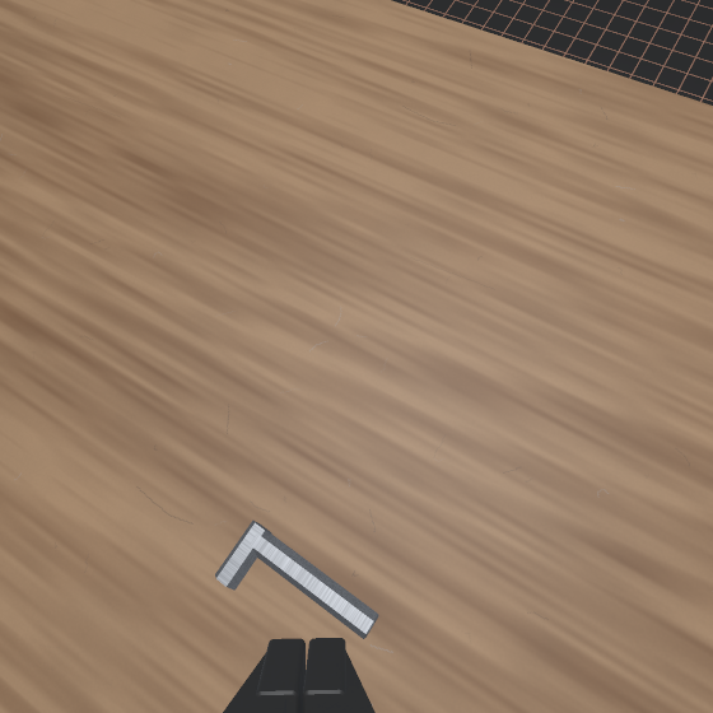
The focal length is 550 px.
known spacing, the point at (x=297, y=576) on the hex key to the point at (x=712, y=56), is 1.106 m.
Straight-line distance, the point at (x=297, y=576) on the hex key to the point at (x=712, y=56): 1.106 m.
